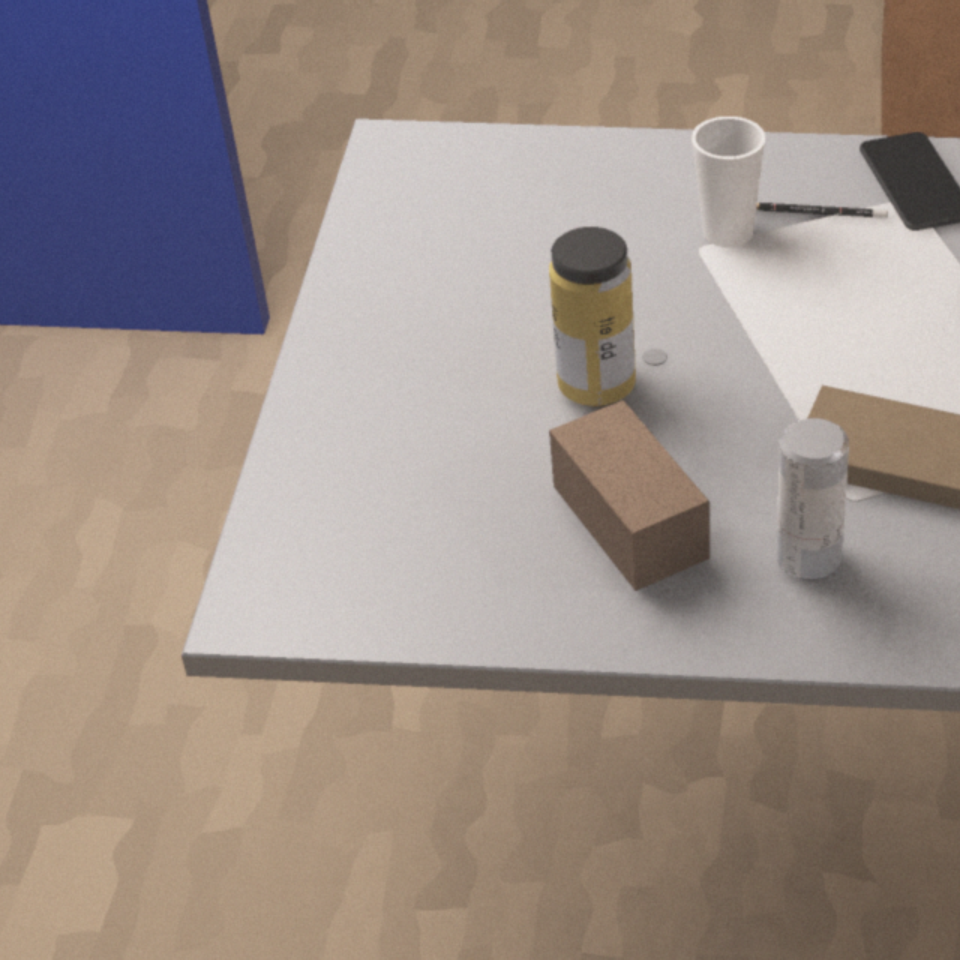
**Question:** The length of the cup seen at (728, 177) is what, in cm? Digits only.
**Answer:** 12

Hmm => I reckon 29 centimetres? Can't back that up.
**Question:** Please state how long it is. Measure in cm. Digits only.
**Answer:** 12

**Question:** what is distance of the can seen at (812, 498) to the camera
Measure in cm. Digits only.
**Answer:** 158

